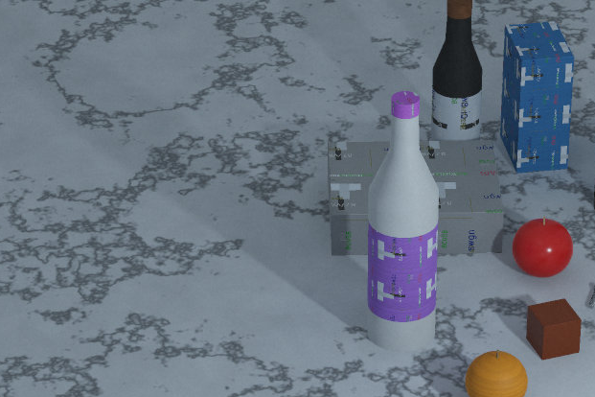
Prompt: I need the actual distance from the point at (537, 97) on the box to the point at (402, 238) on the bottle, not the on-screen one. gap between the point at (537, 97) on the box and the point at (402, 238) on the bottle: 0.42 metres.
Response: A string stretched from the point at (537, 97) on the box to the point at (402, 238) on the bottle would measure 0.42 metres.

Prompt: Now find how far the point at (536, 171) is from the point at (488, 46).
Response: From the point at (488, 46) to the point at (536, 171) it is 0.33 metres.

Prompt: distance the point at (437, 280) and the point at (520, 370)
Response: A straight line from the point at (437, 280) to the point at (520, 370) would be 0.26 metres long.

